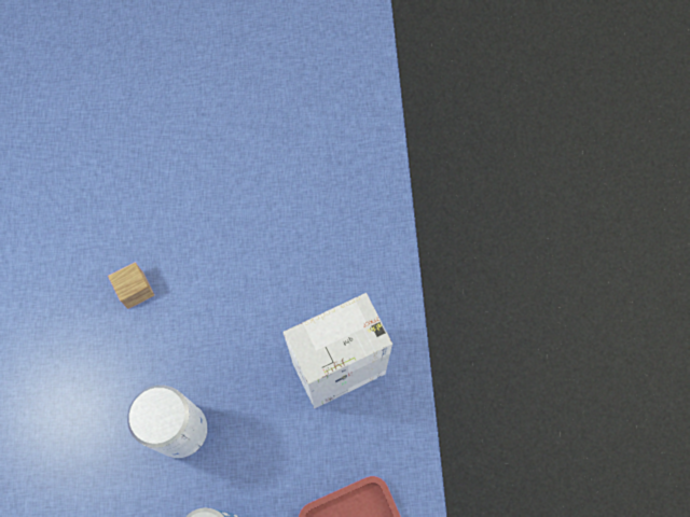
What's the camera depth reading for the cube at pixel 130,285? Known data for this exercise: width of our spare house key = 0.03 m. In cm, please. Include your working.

True size ≈ 3.9 cm
Edges: (117, 292), (146, 278)
Apparent size = sqrt((146 - 117)^2 + (292 - 278)^2) = 32 px
Focal length ≈ 770 px
Depth = focal length * true size / apparent size = 770 * 3.9 / 32 = 93.8 cm
